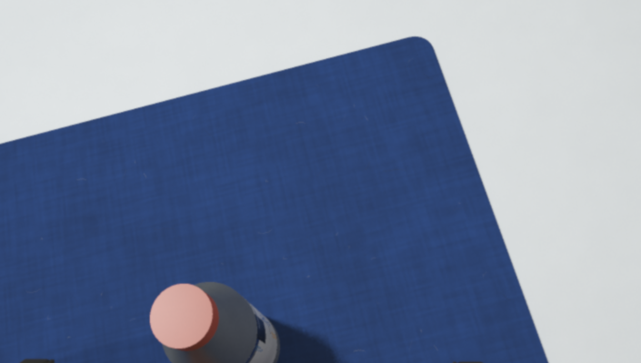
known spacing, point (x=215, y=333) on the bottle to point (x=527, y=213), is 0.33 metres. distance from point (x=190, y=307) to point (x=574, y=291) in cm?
roughly 35.4 cm

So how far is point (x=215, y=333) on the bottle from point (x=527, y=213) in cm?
33 cm

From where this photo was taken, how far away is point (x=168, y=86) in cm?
roughly 65.7 cm

